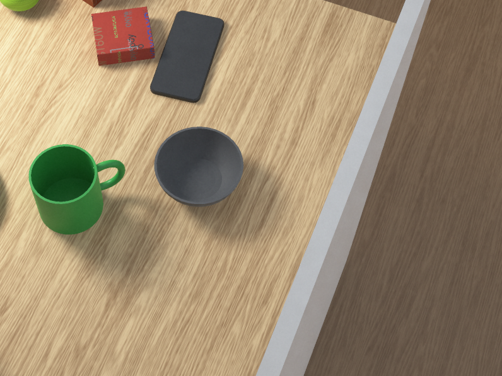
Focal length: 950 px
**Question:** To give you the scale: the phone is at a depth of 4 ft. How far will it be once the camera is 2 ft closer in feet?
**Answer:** 2 ft.

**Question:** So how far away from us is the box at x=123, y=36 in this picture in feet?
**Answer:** 4 ft.

